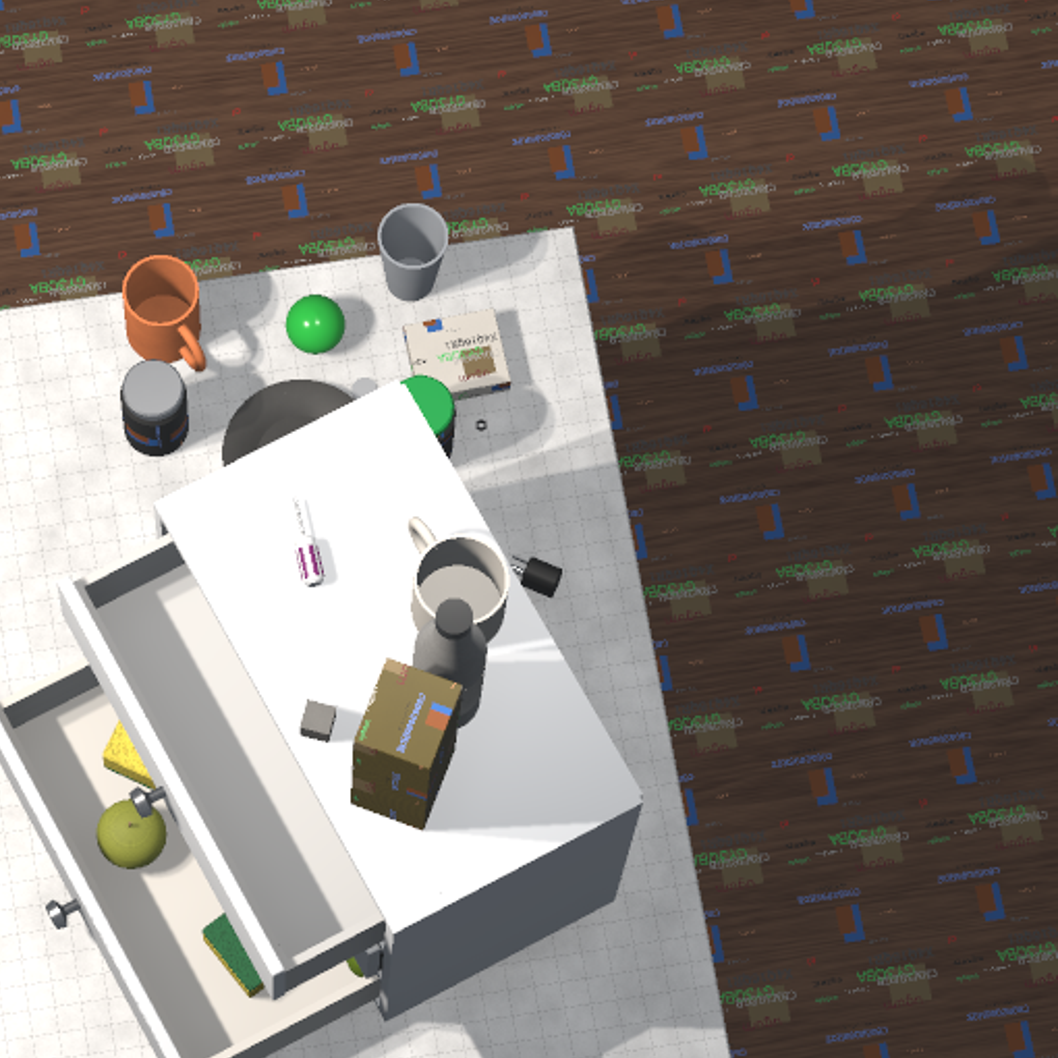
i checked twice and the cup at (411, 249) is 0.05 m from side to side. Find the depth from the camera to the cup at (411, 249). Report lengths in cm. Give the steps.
Real size ≈ 5.0 cm (from the question)
Edges: (380, 252), (442, 252)
Size in the image = 442 − 380 = 62 px
Focal length ≈ 4450 px
Depth = focal length × real size ÷ size in the image = 4450 × 5.0 ÷ 62 = 358.9 cm
